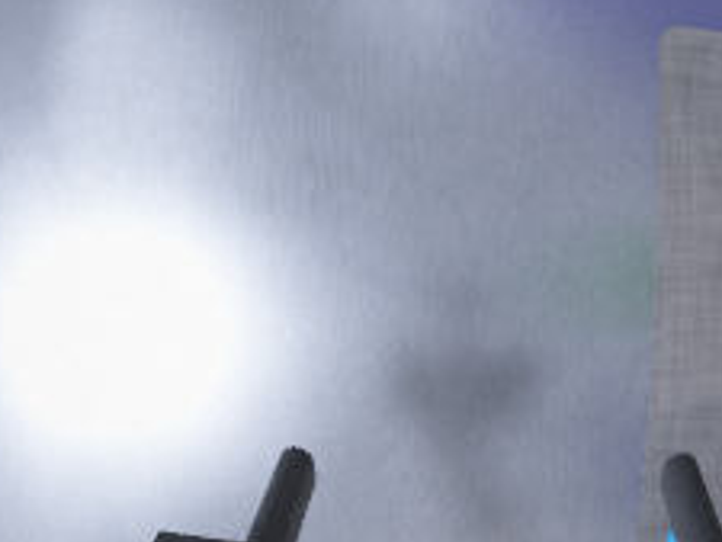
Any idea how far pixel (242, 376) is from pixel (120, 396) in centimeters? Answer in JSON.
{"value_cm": 6}
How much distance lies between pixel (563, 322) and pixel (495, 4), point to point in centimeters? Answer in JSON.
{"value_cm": 13}
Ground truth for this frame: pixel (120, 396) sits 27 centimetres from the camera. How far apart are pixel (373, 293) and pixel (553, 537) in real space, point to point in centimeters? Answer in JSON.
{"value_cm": 12}
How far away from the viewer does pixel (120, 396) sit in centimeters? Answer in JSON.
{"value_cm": 27}
